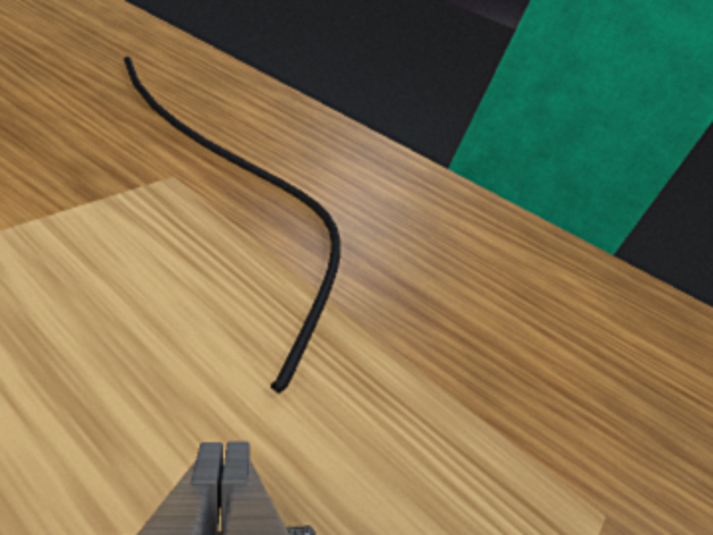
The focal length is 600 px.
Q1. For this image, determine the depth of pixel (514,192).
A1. approx. 156.4 cm

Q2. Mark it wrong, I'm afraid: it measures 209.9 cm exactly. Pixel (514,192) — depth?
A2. 209.9 cm

